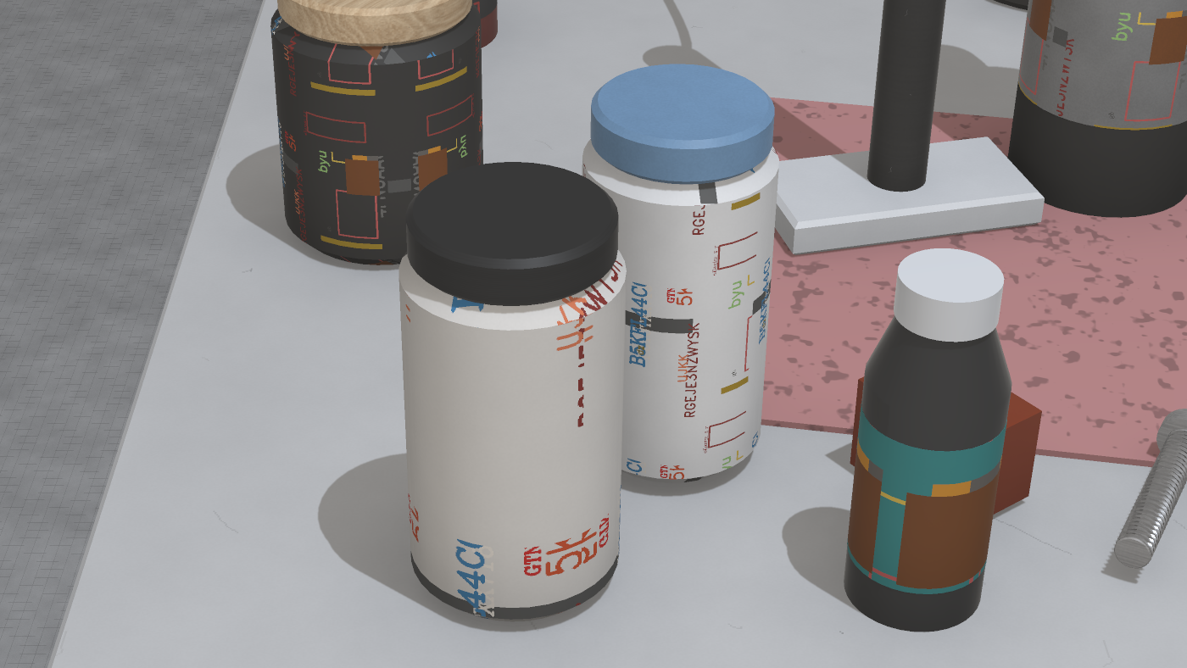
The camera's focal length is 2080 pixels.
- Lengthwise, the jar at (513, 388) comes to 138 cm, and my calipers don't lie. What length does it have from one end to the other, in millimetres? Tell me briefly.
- It looks closer to 138 mm, so I'd double-check that 138 cm.
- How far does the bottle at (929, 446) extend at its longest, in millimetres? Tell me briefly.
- 120 mm.
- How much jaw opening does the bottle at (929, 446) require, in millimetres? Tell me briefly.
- Approximately 42 mm.
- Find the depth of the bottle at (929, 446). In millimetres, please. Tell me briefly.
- I'd estimate 599 mm.
